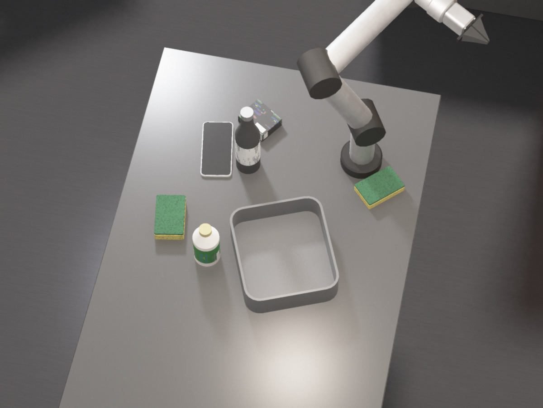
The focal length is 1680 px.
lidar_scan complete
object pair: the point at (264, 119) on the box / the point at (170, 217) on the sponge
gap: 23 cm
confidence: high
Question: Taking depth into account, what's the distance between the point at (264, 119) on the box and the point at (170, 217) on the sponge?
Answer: 23 cm.

